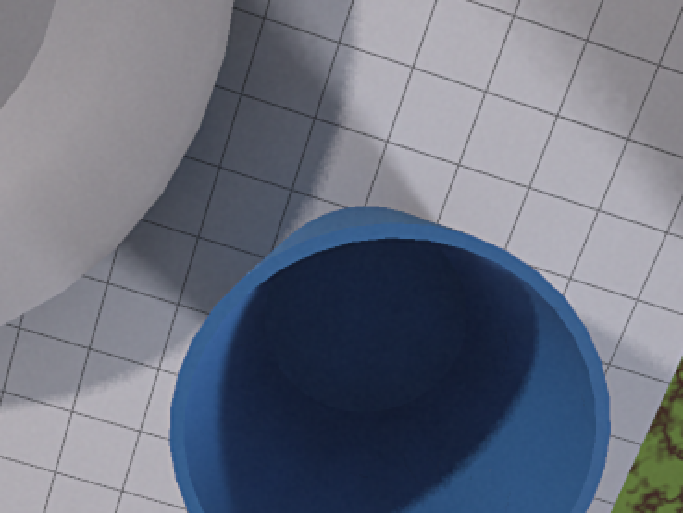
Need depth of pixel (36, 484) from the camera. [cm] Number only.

28.2

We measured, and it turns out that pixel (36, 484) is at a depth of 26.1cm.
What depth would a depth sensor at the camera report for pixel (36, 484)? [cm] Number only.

26.1

